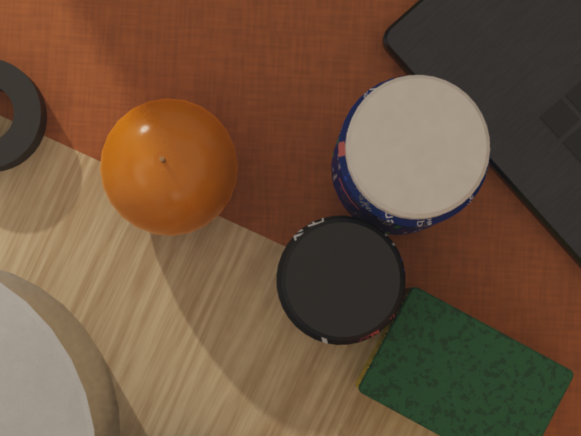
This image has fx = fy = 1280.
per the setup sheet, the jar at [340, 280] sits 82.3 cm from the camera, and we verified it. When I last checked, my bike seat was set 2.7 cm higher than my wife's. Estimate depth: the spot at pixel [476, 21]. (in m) 0.95
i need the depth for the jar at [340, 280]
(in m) 0.823
